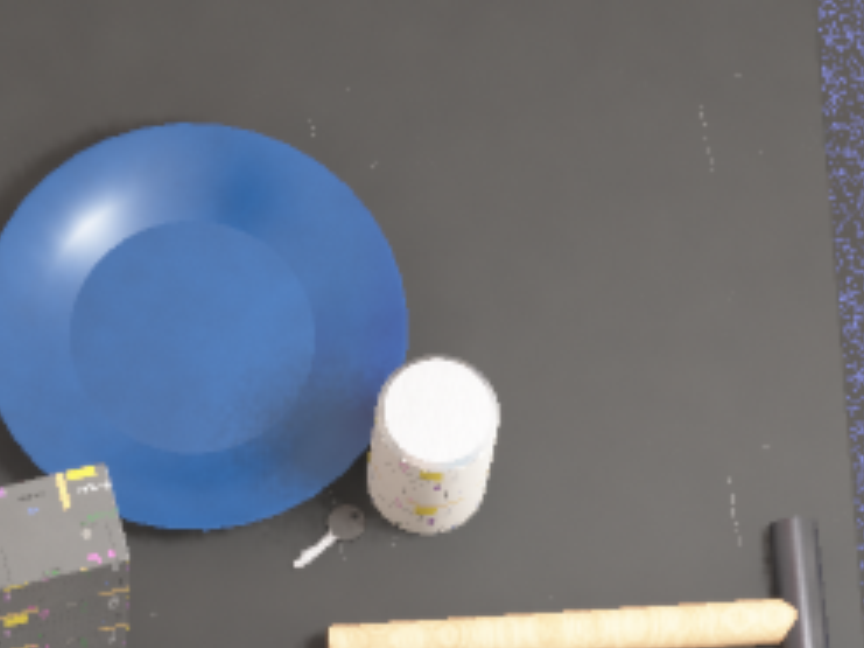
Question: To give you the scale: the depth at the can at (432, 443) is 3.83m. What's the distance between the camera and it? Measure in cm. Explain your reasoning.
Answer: Distance = 383.0 cm (given)
There's nothing to calculate: the depth is 383.0 cm.
